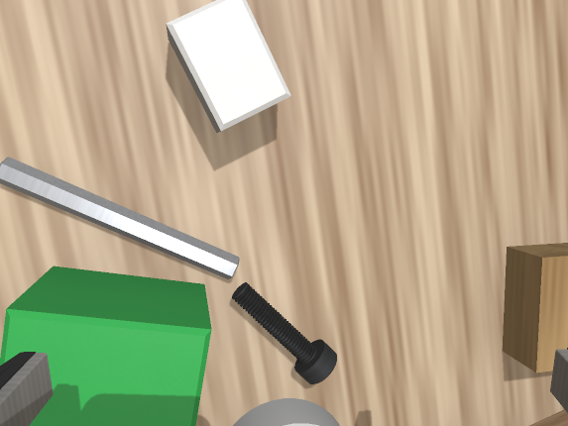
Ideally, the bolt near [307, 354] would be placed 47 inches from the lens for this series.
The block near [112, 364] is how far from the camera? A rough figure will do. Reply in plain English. Roughly 5 inches from the viewpoint.
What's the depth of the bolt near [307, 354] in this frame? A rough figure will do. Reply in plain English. About 7 inches from the camera.
